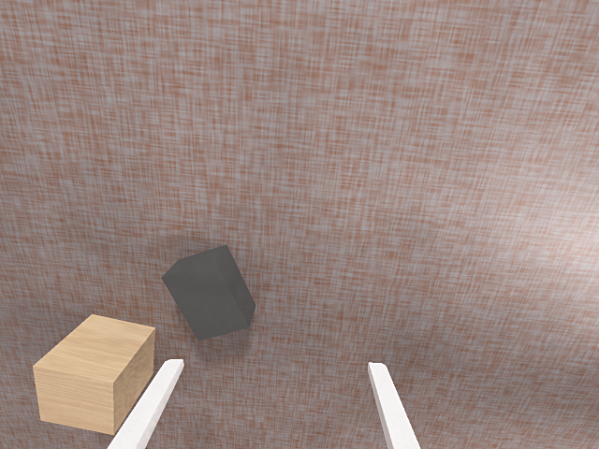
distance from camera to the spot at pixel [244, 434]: 8.7 inches.
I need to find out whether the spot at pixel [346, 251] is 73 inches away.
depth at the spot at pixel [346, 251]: 6.4 inches.
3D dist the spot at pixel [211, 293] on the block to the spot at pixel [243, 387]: 3.8 inches.
